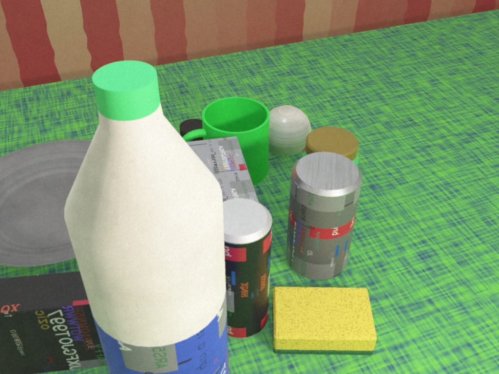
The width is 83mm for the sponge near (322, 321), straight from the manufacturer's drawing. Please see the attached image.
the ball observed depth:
914mm
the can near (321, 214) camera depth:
669mm
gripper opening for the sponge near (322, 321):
83mm
